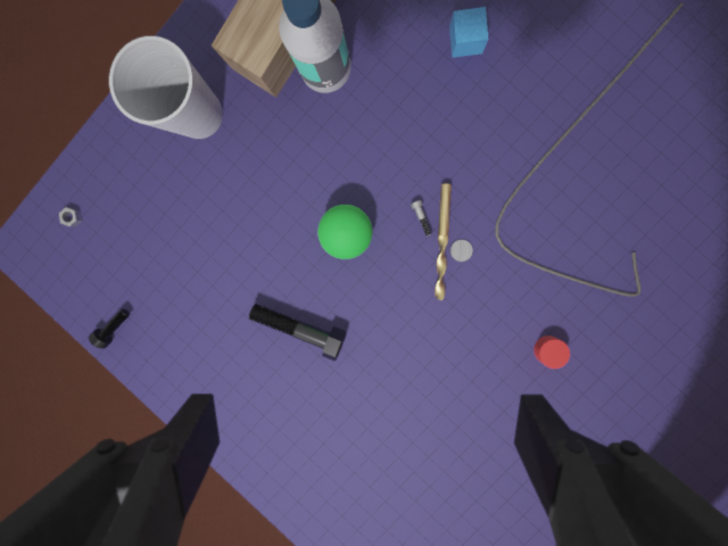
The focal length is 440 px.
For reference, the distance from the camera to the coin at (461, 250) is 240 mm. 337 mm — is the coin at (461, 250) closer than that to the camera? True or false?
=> true
